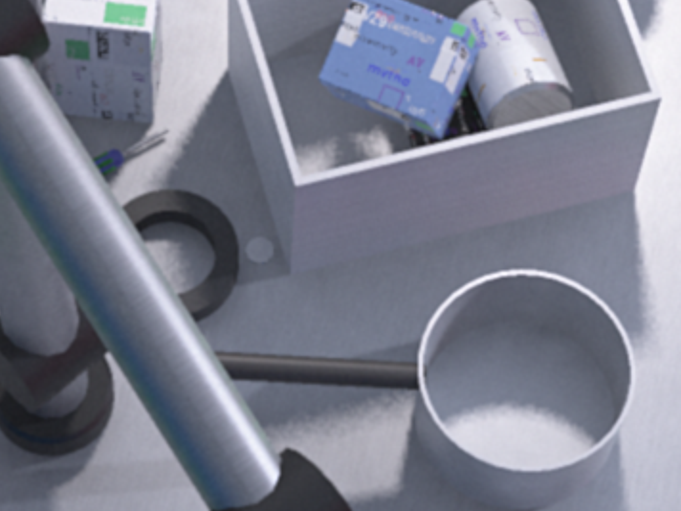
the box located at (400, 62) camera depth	2.45m.
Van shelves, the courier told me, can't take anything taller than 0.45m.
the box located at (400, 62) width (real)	0.11m.
